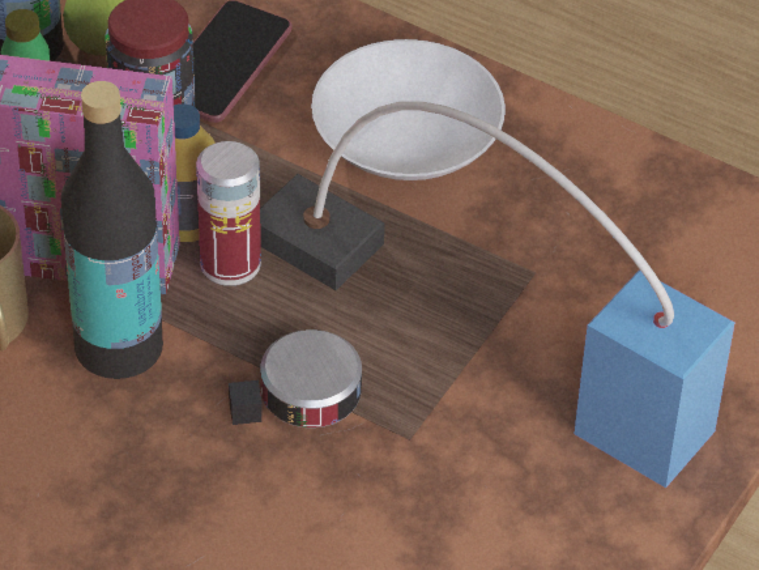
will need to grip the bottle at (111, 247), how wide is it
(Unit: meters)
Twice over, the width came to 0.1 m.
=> 0.1 m.
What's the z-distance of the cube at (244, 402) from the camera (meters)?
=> 3.1 m.
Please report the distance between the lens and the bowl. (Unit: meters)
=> 3.43 m.
